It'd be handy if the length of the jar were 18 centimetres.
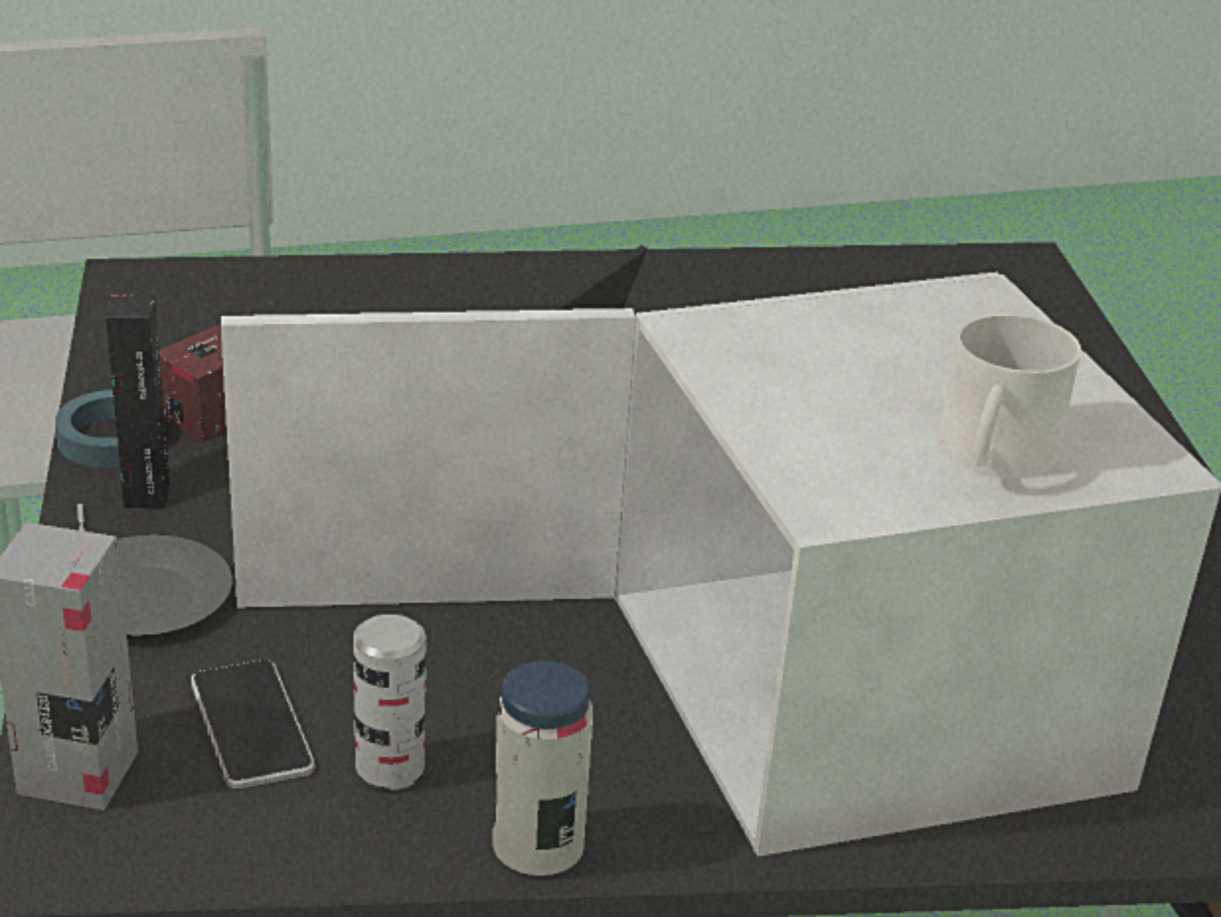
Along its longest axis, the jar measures 16 centimetres.
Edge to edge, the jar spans 6 centimetres.
